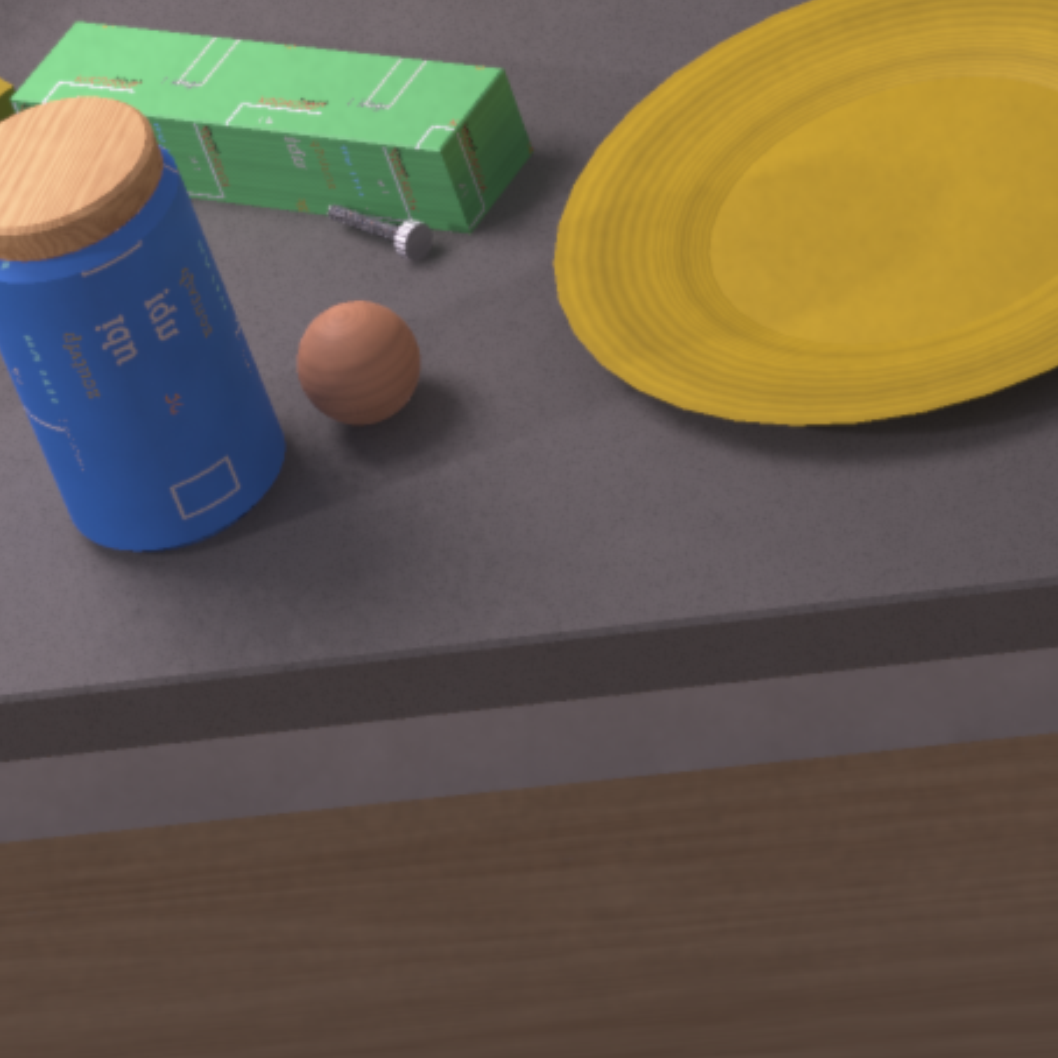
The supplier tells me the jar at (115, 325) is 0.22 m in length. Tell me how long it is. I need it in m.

0.22 m end to end.

